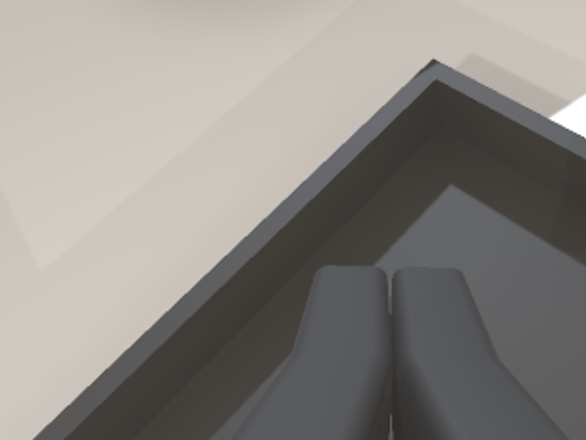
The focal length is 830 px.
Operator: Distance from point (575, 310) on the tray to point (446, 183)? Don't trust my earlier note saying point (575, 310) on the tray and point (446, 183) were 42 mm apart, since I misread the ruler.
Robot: 58 mm
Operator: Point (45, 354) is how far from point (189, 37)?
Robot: 136 mm
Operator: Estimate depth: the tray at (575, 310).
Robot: 230 mm
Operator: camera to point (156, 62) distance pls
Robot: 328 mm
